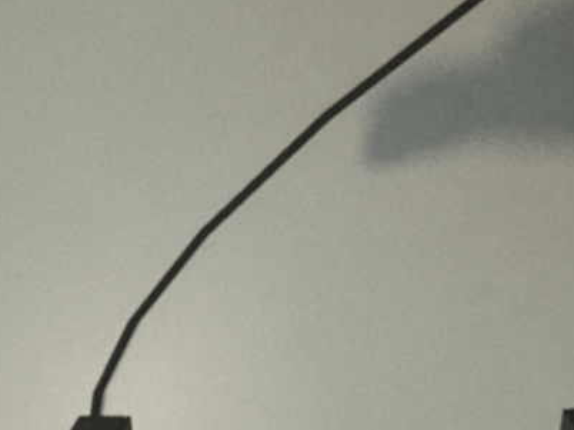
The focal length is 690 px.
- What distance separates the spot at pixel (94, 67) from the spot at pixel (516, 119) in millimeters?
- 147 millimeters
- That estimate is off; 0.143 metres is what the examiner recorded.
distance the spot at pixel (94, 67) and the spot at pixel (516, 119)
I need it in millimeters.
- 143 millimeters
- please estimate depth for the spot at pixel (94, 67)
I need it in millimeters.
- 240 millimeters
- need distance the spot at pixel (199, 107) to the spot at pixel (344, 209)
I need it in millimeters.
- 61 millimeters
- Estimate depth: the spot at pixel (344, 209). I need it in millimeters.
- 234 millimeters
